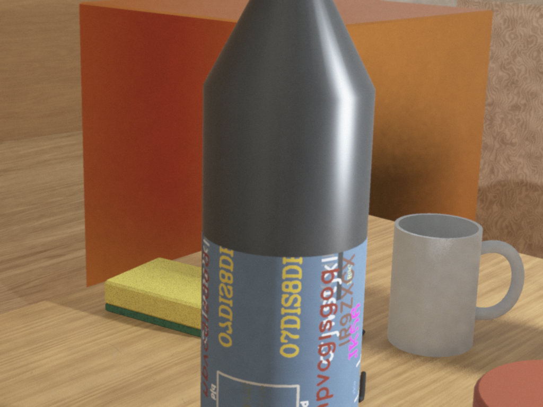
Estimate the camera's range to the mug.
74 cm, roughly.

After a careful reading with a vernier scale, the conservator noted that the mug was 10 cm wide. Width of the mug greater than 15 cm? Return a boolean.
False

